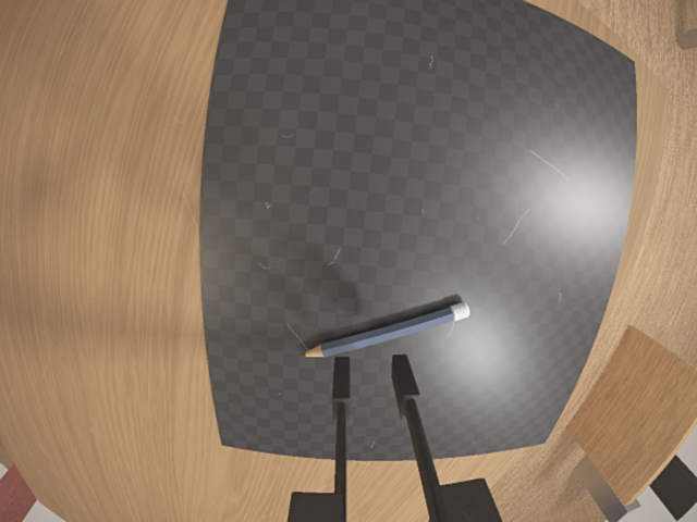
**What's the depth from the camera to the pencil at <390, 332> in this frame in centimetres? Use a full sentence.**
In camera coordinates, the pencil at <390, 332> has a depth of 17.1 centimetres.

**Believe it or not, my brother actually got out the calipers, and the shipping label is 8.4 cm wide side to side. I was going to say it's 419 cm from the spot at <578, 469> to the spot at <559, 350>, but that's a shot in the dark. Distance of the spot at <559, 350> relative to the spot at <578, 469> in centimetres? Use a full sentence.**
Taking depth into account, the spot at <578, 469> and the spot at <559, 350> are 241.6 centimetres apart.

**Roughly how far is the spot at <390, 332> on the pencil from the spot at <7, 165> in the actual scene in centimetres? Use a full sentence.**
A straight line from the spot at <390, 332> on the pencil to the spot at <7, 165> would be 33.1 centimetres long.

